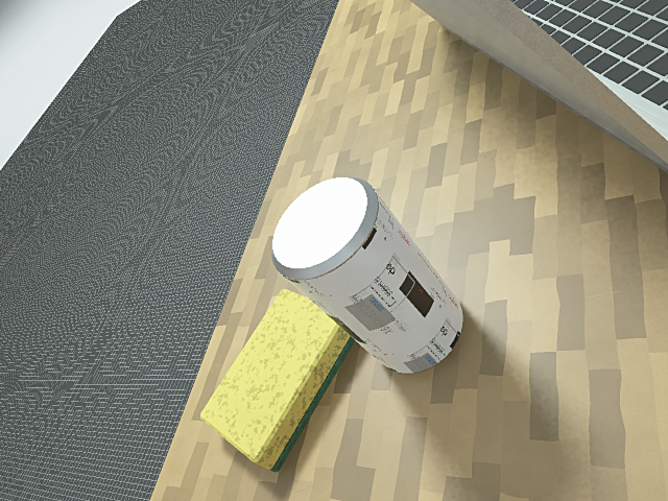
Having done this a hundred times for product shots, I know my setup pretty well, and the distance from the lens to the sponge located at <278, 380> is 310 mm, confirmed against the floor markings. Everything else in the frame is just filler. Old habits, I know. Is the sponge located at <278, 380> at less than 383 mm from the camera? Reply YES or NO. YES
